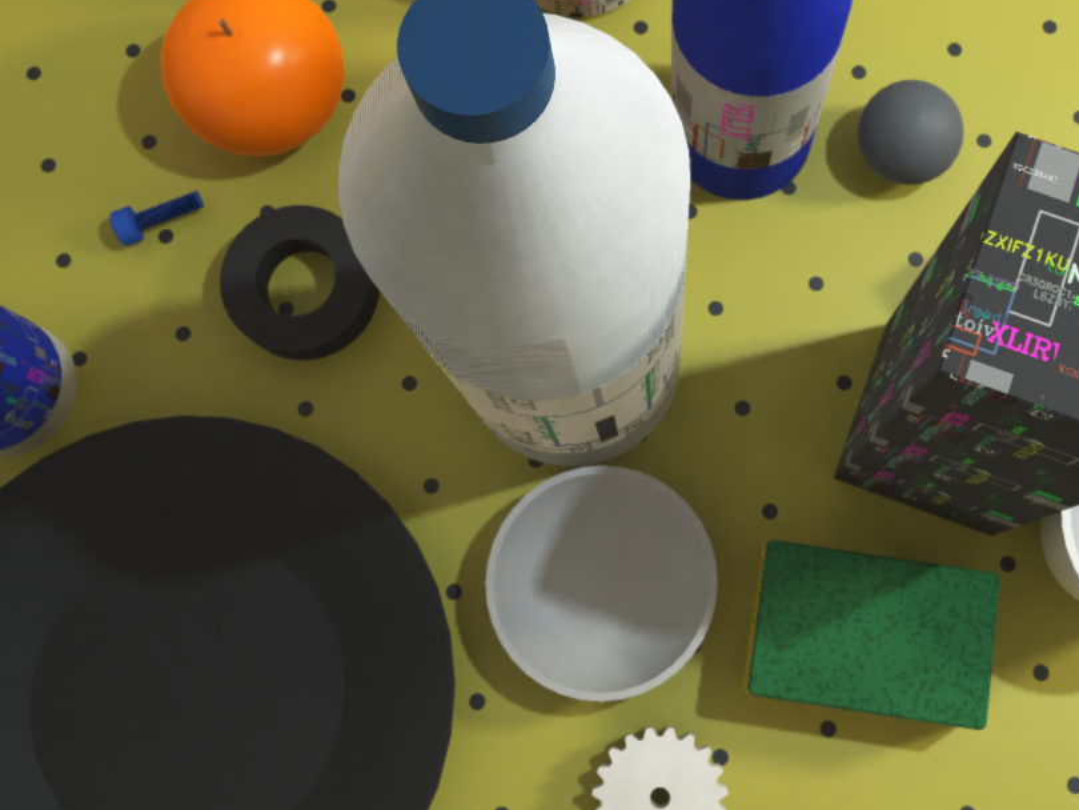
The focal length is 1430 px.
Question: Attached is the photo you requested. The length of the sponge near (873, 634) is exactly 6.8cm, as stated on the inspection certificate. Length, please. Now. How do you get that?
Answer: Real size ≈ 6.8 cm, as given
Answer: 6.8 cm
